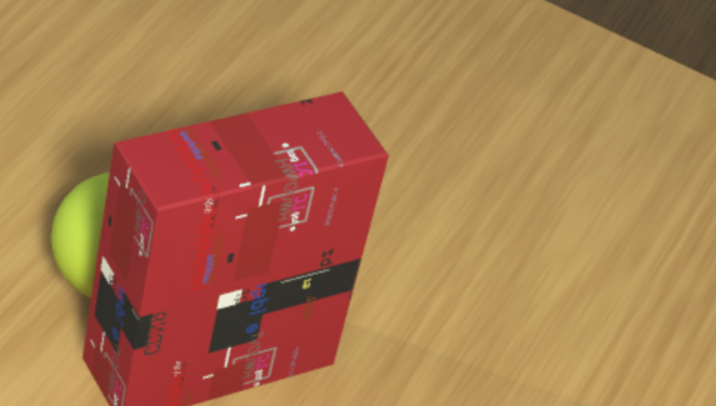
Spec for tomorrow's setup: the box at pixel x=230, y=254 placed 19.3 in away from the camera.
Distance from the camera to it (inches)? Roughly 24.5 in from the viewpoint.
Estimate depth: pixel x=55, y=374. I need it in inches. Pixel x=55, y=374 sits about 26.2 in away.
